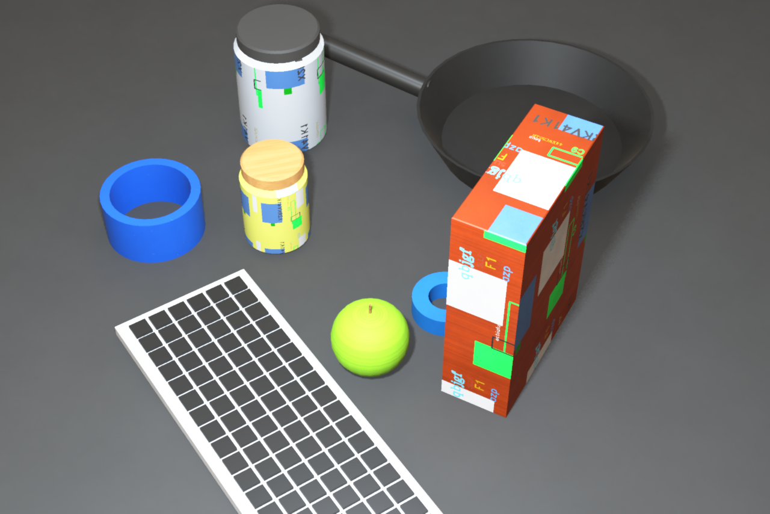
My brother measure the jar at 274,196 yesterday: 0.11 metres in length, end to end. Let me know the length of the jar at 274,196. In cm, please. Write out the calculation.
Physical size = 11.0 cm (from the question)
There's nothing to calculate: the length is 11.0 cm.
